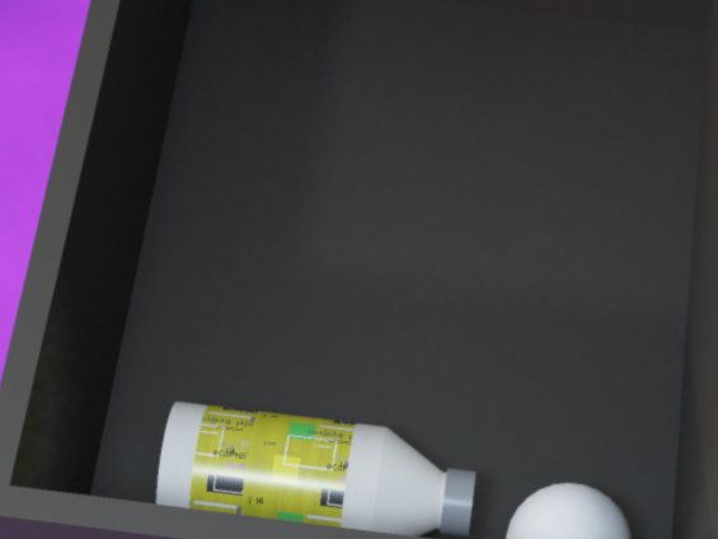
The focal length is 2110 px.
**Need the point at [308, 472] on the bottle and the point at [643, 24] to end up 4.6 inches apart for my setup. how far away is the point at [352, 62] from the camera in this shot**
44 inches

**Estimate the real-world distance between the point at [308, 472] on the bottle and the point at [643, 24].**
13.4 inches

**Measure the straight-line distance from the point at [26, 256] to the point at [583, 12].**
12.7 inches

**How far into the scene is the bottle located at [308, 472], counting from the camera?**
37 inches

